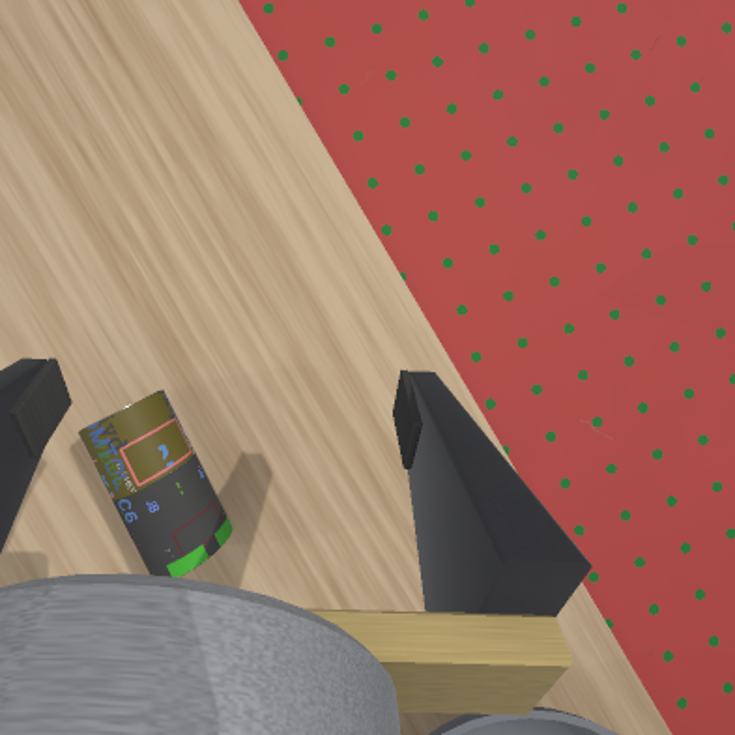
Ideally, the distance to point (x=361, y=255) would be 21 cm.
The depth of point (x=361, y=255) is 19 cm.
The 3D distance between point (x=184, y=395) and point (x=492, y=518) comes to 15 cm.
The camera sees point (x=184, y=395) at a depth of 18.4 cm.
